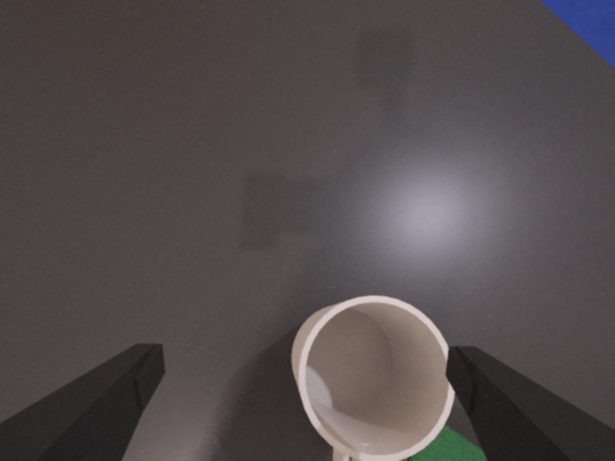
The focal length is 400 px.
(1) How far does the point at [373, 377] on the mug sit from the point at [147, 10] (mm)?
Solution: 347
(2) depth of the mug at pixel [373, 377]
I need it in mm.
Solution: 279
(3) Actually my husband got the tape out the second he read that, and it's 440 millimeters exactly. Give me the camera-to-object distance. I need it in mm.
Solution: 440
